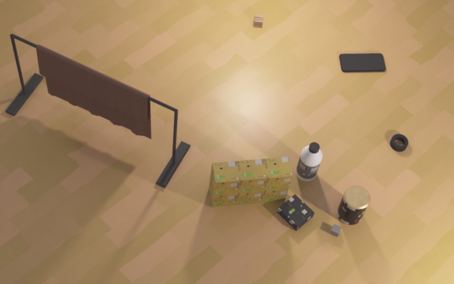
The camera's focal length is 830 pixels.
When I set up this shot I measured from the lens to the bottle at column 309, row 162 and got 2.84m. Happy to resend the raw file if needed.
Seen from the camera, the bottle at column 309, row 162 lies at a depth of 2.84m.
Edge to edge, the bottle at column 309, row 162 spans 0.07m.
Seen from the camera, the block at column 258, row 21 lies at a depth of 3.26m.
